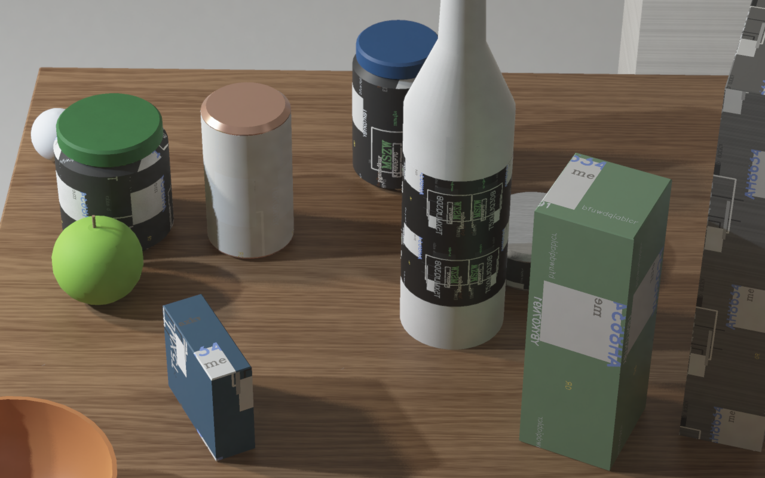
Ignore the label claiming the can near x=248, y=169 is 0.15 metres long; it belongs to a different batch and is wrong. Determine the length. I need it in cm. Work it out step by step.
Distance ≈ 154.0 cm
Opposite edges: (245, 82), (249, 258)
Size in pixels = √((249 - 245)² + (258 - 82)²) = 176 px
Focal length ≈ 2060 px
True size = distance × size in pixels / focal length = 154.0 × 176 / 2060 = 13.2 cm
